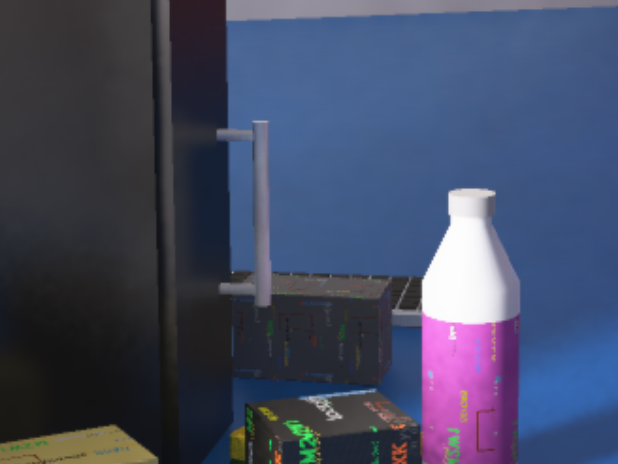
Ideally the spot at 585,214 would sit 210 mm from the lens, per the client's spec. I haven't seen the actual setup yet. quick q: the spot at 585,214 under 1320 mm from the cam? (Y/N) N
